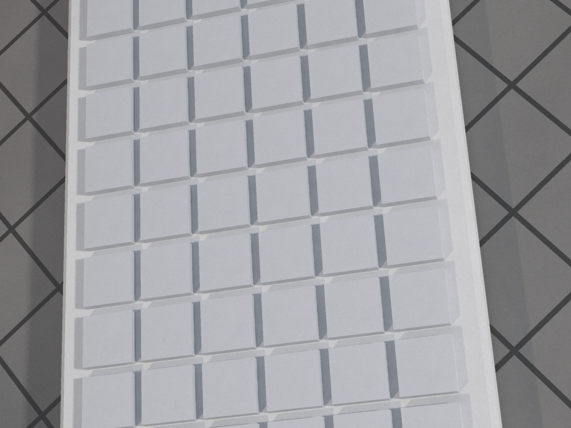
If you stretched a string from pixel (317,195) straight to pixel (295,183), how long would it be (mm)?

7 millimeters

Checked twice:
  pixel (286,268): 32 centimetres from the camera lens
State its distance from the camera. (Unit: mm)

320 millimeters

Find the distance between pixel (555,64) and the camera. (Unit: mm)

337 millimeters

